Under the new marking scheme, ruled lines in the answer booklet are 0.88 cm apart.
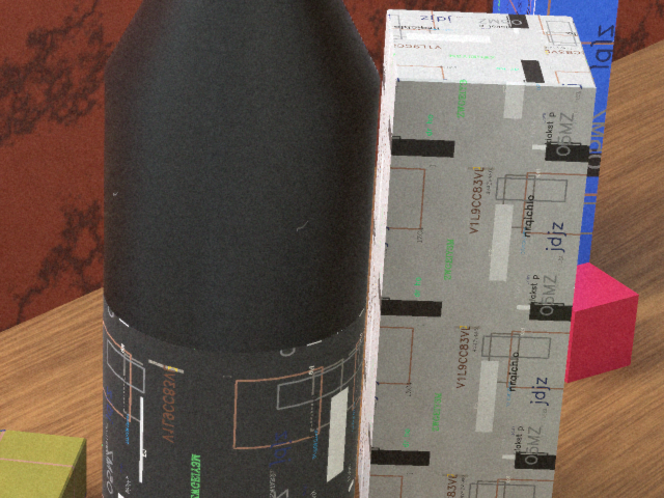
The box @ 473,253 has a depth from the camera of 82 cm.
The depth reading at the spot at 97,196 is 142 cm.
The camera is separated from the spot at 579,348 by 101 cm.
